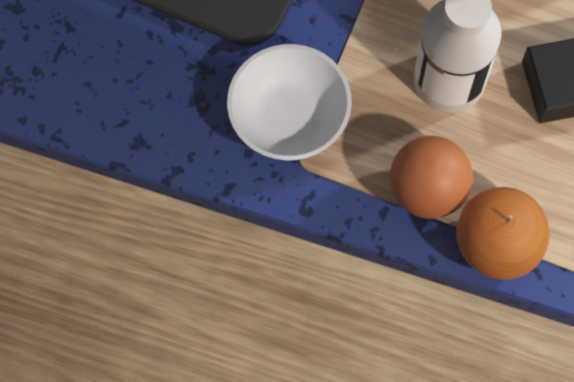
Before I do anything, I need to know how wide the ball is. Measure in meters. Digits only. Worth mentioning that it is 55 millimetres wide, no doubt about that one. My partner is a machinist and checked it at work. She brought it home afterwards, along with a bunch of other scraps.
0.055

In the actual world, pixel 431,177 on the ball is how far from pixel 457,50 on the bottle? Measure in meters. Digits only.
0.085

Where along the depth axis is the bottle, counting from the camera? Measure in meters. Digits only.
0.853

